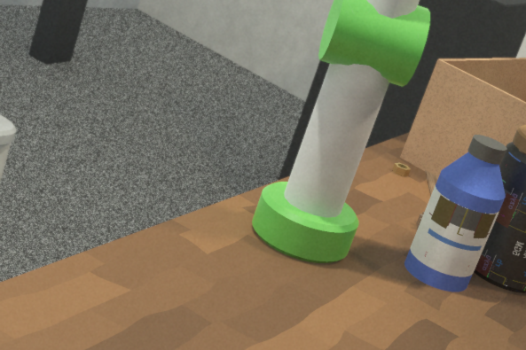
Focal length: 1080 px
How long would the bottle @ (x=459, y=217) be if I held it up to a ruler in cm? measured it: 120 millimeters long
It's 12 cm long.
